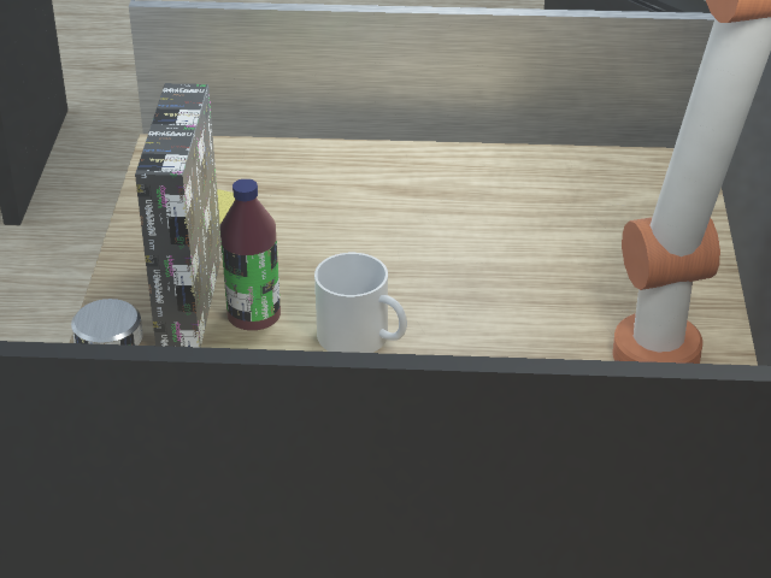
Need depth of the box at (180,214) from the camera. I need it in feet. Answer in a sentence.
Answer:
It's about 6 ft away.
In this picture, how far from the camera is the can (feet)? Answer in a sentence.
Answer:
It's 6.3 ft away.
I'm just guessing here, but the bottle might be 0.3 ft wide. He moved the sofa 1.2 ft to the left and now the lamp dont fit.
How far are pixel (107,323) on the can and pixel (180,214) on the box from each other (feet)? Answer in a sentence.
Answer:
It's about 0.7 ft.
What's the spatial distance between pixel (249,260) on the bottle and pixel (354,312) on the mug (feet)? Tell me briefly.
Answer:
About 0.5 ft.
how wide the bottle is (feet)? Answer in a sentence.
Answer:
My estimate is 0.2 ft.
